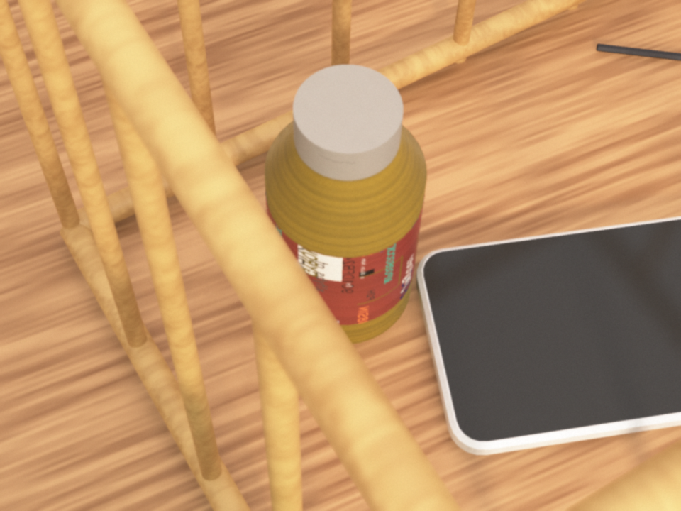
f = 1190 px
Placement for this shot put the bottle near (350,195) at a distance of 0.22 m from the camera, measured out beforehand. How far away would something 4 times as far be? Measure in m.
0.88 m.
